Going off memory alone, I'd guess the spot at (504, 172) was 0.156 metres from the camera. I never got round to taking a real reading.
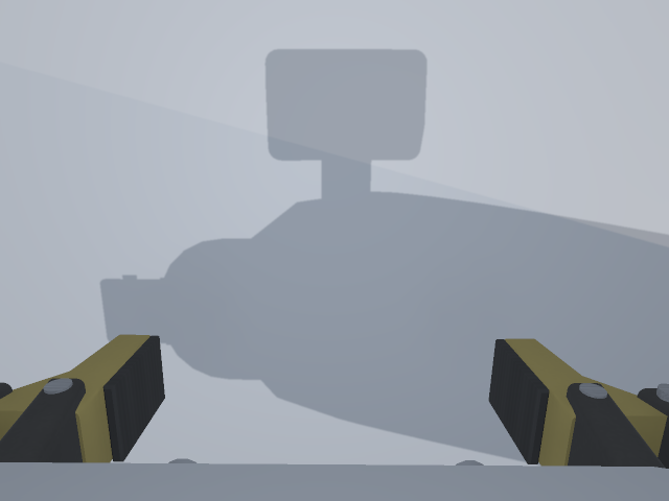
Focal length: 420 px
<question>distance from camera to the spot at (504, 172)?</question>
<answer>0.133 metres</answer>
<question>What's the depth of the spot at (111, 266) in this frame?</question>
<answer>0.139 metres</answer>
